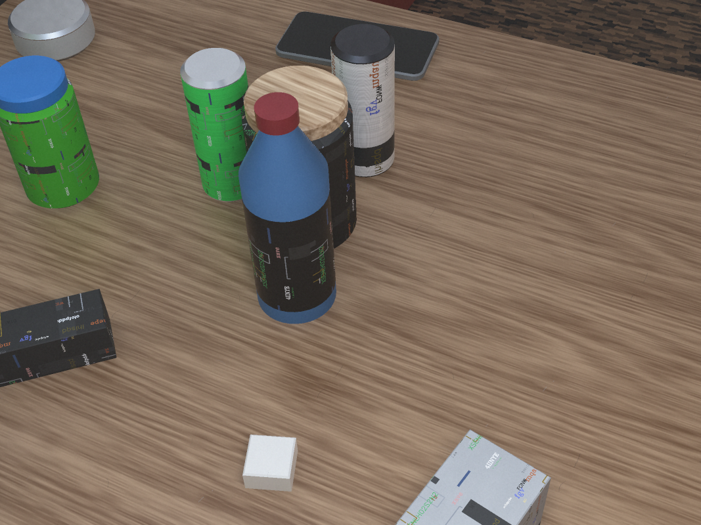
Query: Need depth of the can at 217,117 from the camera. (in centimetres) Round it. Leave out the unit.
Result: 81
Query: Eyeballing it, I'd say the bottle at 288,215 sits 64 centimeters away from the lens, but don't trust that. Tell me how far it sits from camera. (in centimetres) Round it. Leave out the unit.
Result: 70
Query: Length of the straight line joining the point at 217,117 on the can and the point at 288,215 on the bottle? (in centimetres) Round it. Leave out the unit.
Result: 15
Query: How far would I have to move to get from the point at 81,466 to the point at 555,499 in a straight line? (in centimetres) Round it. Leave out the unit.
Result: 34
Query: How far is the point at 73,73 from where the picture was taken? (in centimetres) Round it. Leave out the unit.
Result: 102
